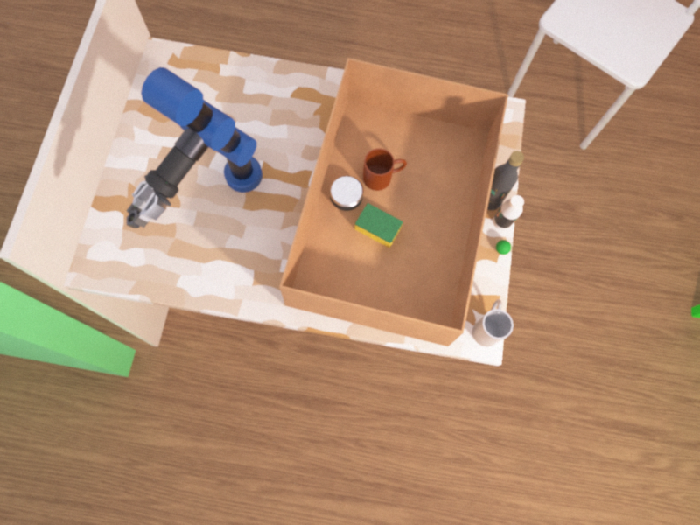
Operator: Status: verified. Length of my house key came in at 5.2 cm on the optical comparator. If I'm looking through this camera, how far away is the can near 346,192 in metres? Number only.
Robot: 1.45
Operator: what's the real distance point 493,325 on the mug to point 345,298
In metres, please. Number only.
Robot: 0.36
